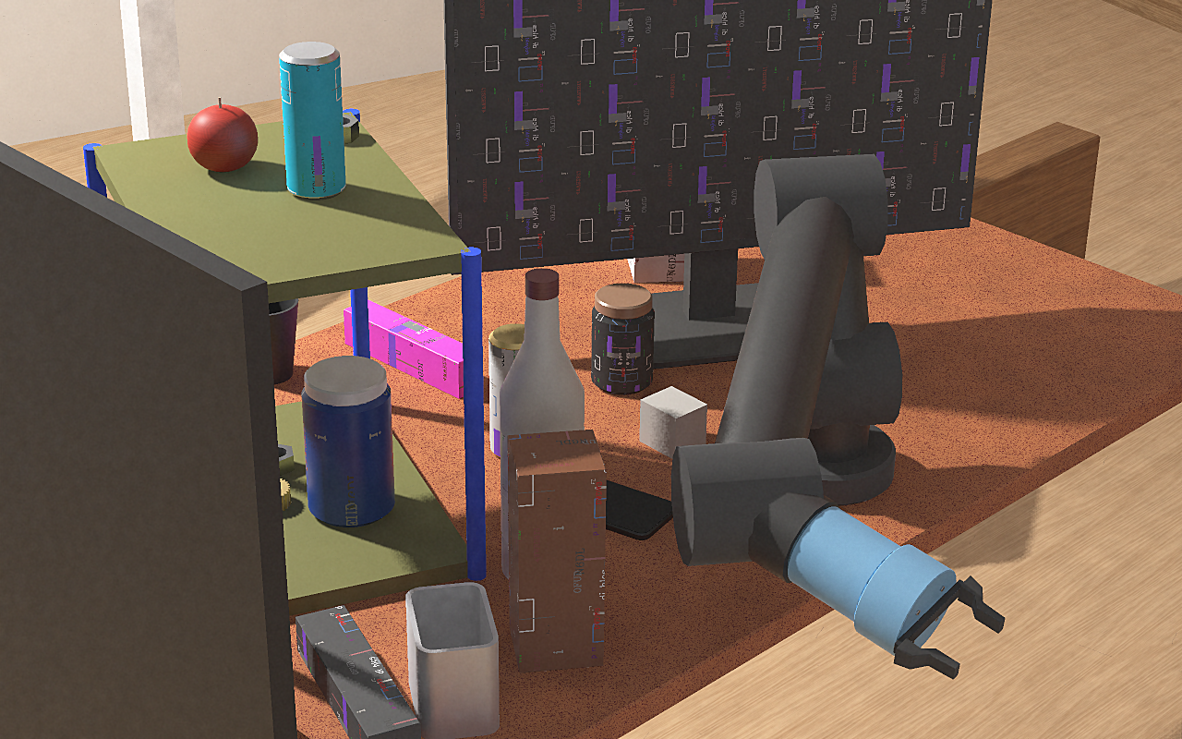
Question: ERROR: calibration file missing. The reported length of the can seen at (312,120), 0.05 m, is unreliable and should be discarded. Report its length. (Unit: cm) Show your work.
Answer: Depth ≈ 192.4 cm
Edge pixels: (308, 41), (318, 200)
Size in the image = sqrt((318 - 308)^2 + (200 - 41)^2) = 159 px
Focal length ≈ 2160 px
Real size = depth * size in the image / focal length = 192.4 * 159 / 2160 = 14.2 cm
